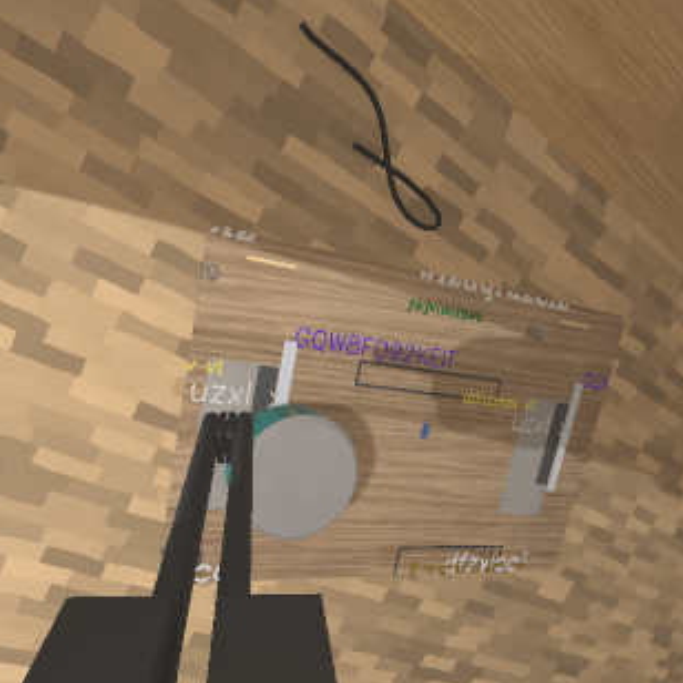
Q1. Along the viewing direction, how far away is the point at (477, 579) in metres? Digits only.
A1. 0.437

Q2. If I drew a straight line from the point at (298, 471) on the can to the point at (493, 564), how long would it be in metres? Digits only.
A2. 0.242

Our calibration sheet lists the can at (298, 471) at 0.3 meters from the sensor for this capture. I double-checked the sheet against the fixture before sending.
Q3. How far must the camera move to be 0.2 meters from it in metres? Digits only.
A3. 0.1

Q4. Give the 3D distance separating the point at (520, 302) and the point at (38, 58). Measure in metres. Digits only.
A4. 0.354

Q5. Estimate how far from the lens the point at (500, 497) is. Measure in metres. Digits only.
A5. 0.434

